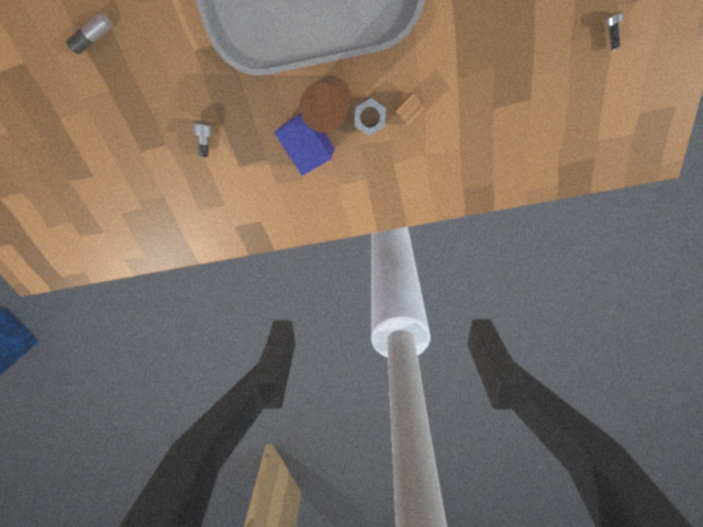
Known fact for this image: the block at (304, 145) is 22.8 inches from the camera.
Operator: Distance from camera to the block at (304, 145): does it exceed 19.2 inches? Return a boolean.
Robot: True
